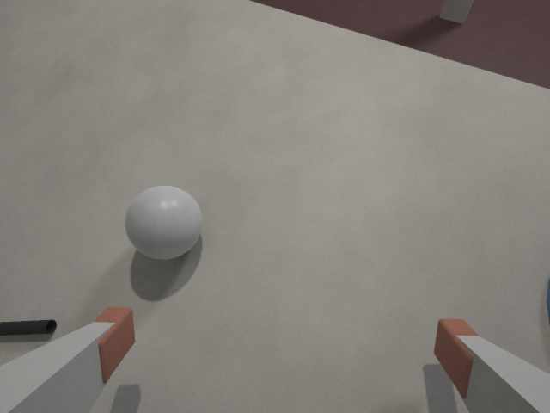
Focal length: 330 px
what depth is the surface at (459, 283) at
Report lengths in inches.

It's about 5.2 inches away.

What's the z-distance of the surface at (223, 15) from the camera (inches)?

About 8.8 inches from the camera.

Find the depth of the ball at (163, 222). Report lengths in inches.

Estimated at 5.2 inches.

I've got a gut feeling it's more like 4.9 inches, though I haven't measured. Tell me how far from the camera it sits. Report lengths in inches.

Its depth is about 5.2 inches.

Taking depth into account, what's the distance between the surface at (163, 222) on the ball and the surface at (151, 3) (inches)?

It comes to 7.8 inches.

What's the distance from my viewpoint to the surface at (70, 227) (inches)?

I'd say 6.8 inches.

